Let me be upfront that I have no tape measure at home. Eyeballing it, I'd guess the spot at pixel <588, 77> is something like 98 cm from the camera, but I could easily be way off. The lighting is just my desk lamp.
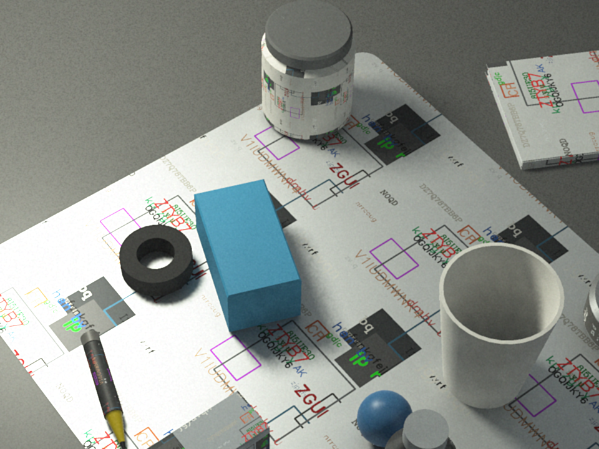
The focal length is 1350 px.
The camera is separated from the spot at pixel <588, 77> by 126.4 cm.
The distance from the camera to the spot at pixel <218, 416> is 100 cm.
